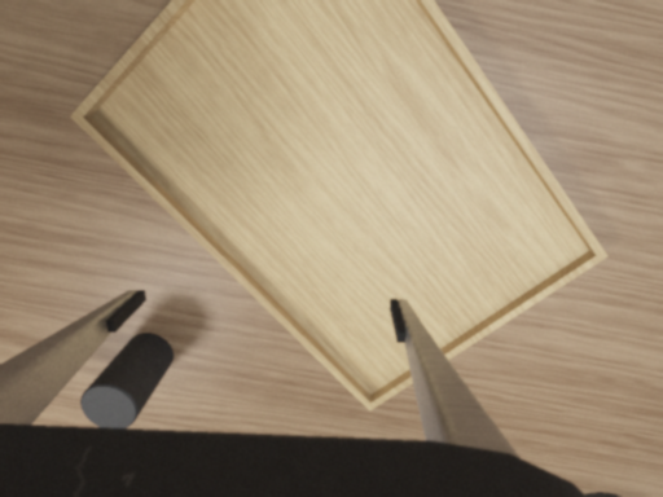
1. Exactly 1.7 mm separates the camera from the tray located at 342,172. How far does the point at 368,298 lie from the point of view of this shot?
323 mm
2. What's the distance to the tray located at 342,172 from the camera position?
1.7 mm can't be right. It looks like about 289 mm.
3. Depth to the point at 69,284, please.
329 mm
